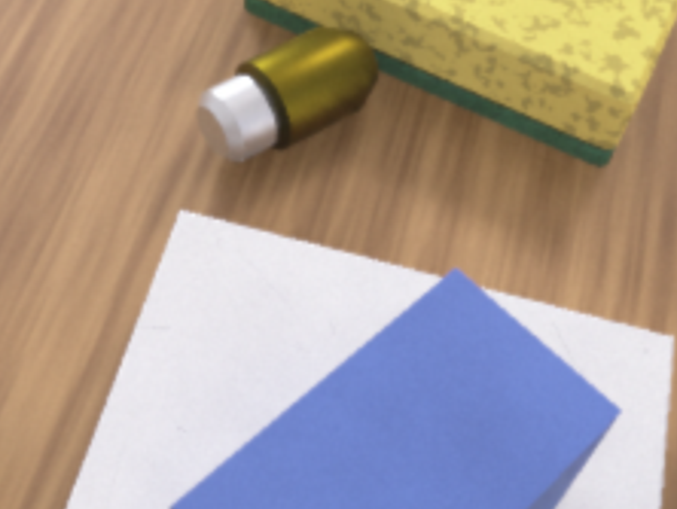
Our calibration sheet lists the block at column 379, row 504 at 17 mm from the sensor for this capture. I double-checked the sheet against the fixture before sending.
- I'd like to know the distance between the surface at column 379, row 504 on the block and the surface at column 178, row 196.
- about 12.4 cm
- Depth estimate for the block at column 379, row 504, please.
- It looks closer to 17.4 cm, so I'd double-check that 17 mm.
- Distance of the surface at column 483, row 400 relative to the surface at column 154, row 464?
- about 6.5 cm
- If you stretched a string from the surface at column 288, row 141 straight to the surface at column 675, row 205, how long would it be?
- about 9.6 cm
